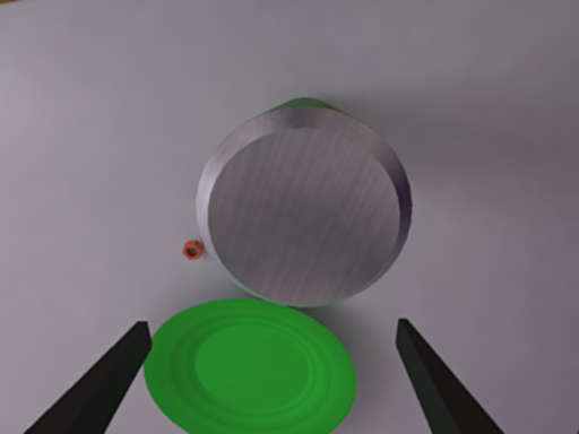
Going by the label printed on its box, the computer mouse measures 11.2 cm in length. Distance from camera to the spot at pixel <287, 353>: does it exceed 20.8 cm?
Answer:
Yes.
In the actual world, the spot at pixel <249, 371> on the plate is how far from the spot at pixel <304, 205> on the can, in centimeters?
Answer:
24.8 cm.
